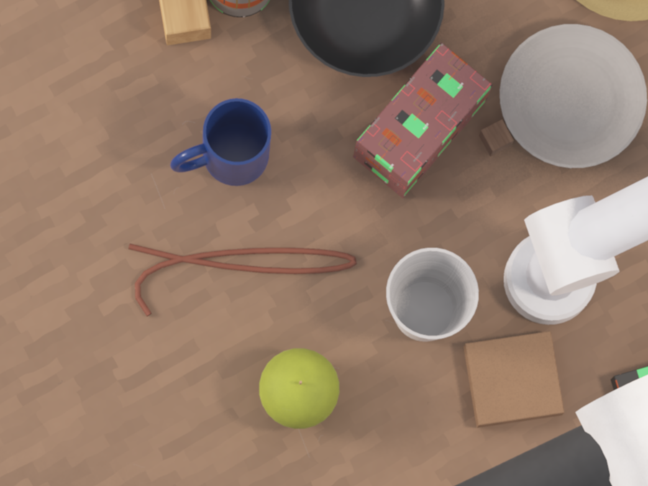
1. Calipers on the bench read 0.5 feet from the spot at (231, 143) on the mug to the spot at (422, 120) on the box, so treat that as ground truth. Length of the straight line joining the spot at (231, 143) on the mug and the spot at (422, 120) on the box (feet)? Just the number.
0.5
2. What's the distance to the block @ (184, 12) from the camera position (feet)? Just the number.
7.1
